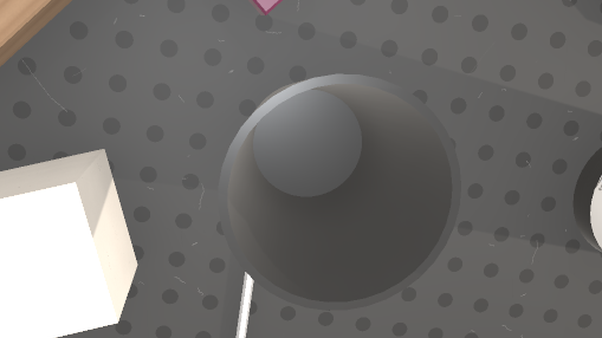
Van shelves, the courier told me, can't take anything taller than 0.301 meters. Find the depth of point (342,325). roughly 0.31 meters
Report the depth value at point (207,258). roughly 0.293 meters
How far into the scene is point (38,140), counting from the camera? roughly 0.271 meters
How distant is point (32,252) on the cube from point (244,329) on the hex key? roughly 0.111 meters
